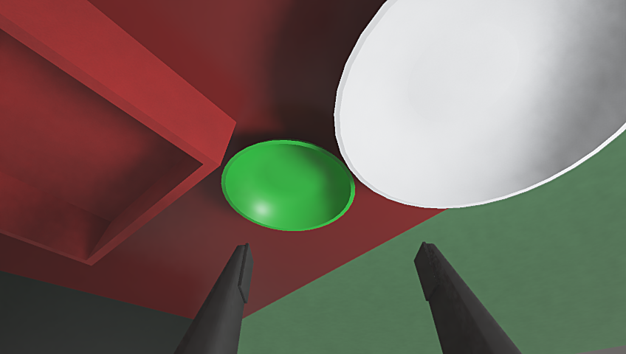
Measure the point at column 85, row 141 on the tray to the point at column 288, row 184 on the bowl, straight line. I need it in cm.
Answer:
16.1
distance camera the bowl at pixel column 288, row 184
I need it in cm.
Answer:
24.6
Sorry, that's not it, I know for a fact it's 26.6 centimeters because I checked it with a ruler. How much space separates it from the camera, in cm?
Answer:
26.6
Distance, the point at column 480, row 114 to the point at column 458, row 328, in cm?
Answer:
15.8
